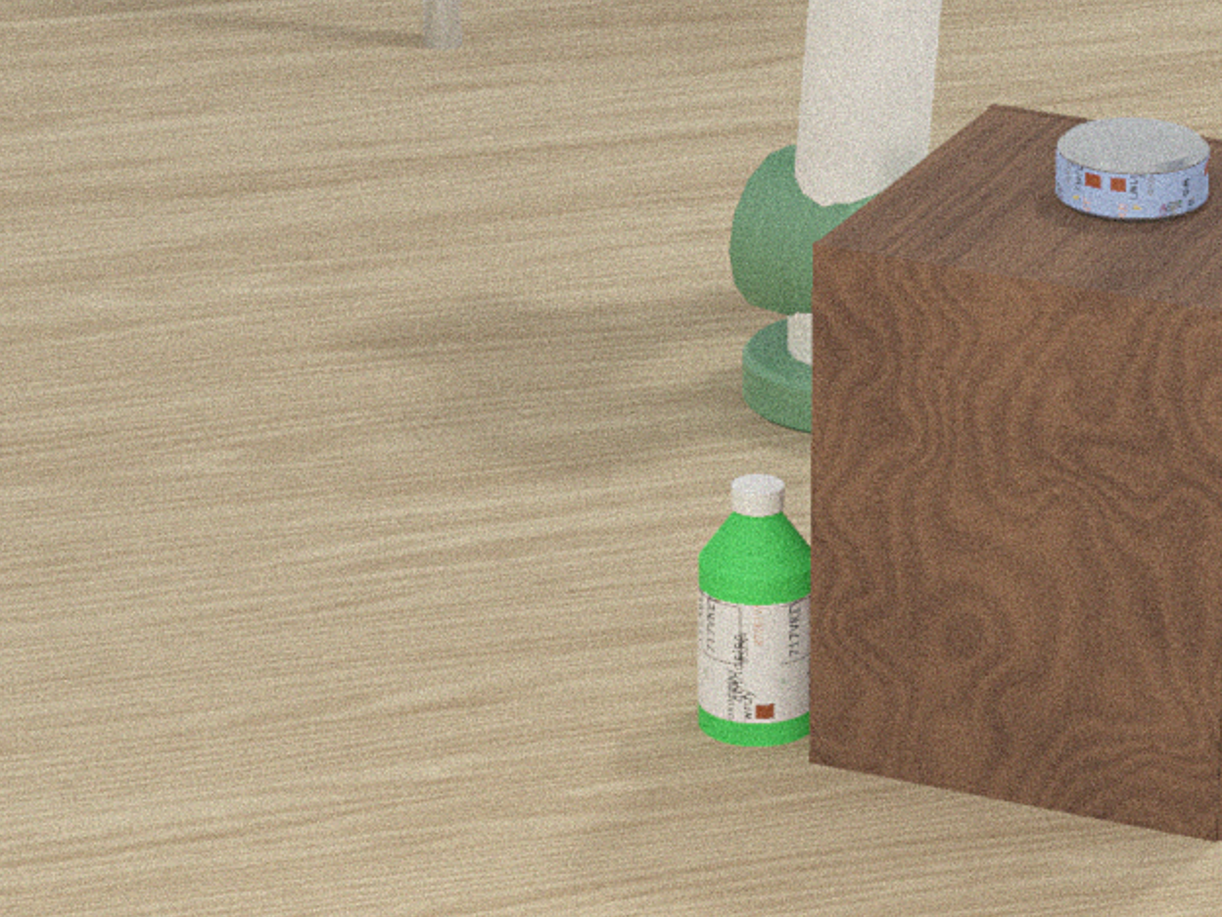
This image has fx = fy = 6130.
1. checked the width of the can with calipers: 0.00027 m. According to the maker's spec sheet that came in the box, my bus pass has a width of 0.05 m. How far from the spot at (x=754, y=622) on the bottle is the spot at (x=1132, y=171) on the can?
0.34 m
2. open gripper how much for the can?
It looks closer to 0.08 m, so I'd double-check that 0.00027 m.
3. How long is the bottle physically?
0.16 m
